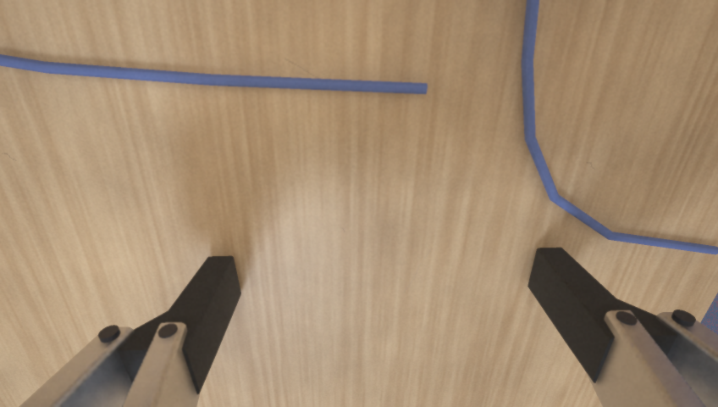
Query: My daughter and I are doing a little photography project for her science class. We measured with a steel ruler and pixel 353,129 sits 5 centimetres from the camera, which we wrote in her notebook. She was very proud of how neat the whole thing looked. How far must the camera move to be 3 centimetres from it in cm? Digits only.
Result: 2
